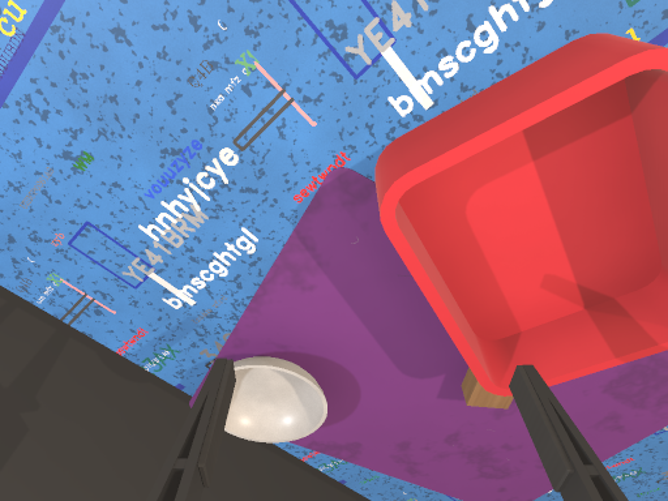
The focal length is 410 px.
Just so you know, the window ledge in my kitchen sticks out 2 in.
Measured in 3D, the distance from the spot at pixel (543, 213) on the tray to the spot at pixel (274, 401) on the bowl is 10 in.
